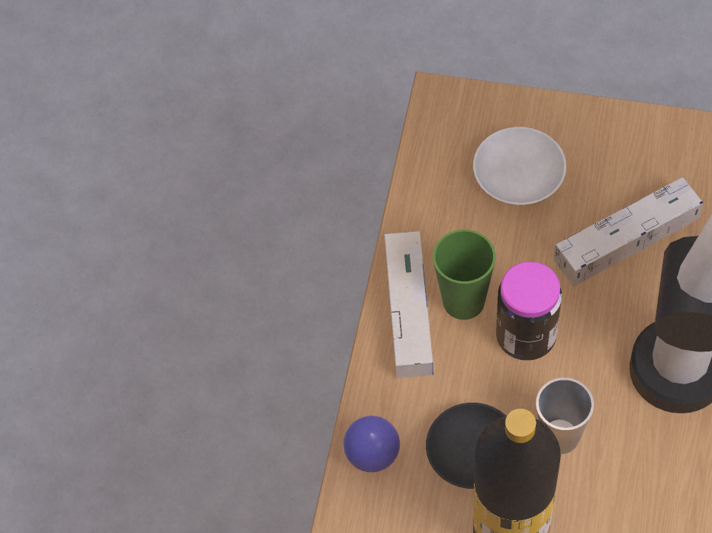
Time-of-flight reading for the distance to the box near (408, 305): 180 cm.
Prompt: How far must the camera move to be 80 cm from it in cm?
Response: 100

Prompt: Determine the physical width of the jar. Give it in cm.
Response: 7

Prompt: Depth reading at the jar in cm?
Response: 169

